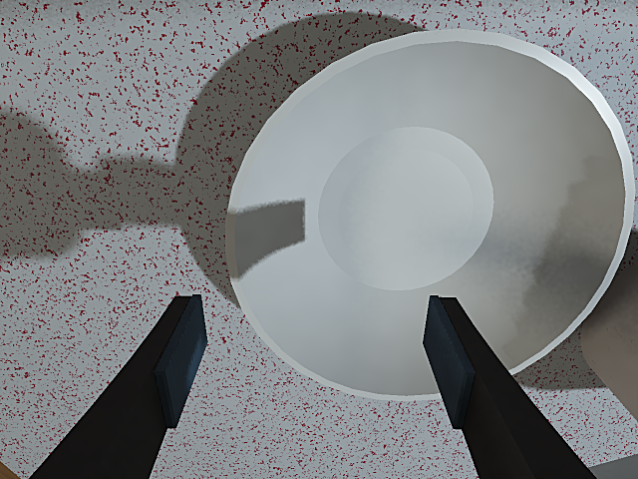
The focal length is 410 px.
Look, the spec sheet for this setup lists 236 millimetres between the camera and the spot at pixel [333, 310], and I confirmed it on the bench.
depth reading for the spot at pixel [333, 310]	236 millimetres
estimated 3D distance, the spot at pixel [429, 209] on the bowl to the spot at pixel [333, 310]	79 millimetres
